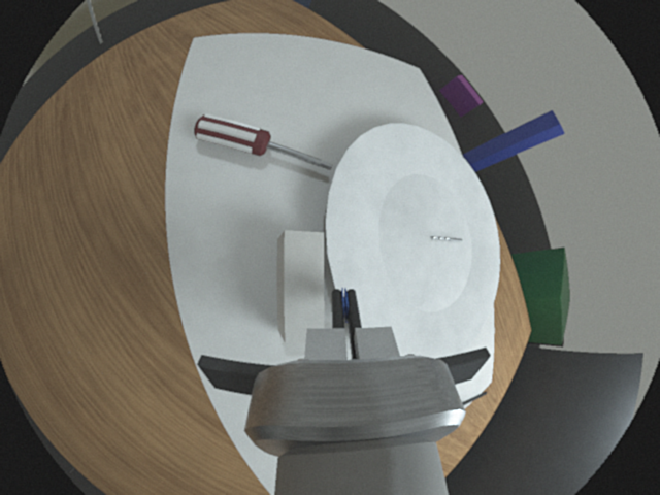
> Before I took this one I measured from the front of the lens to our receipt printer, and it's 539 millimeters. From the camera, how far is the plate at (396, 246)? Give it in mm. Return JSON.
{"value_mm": 190}
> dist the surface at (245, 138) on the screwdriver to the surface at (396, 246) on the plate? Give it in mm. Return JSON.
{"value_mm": 154}
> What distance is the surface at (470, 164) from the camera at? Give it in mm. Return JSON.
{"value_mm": 1208}
